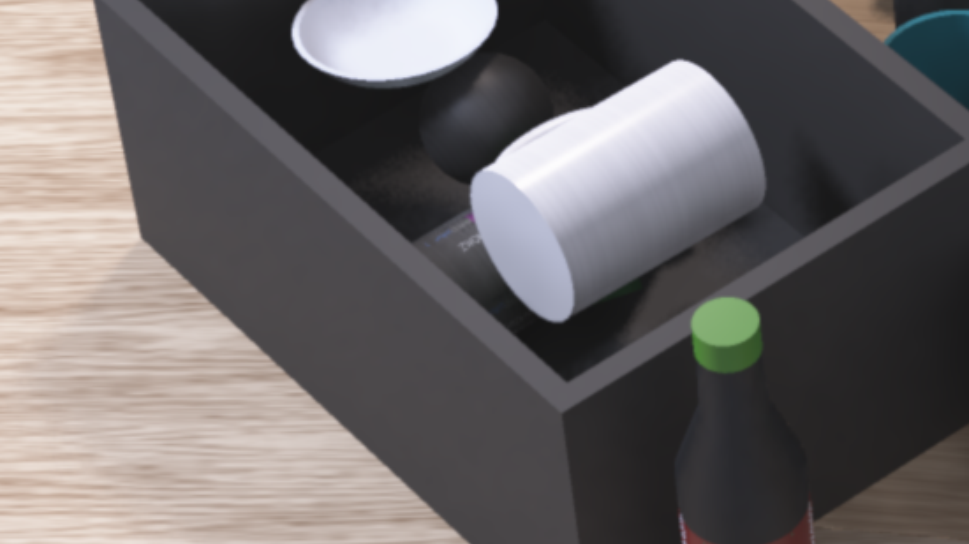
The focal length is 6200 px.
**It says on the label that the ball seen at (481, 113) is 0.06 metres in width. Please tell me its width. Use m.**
0.06

